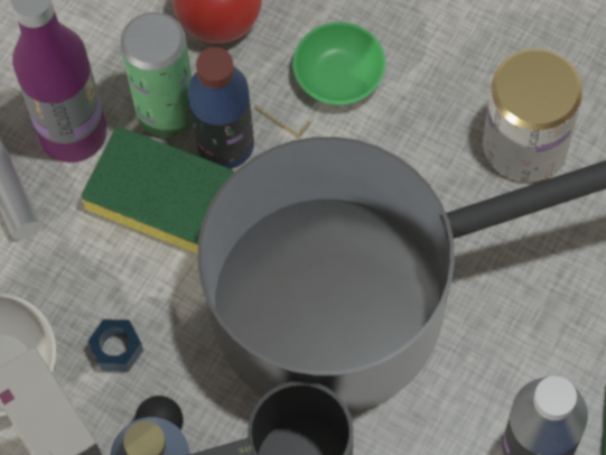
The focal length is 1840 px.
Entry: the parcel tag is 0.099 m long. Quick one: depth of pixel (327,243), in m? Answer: 1.55
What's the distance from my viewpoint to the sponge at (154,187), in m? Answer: 1.55
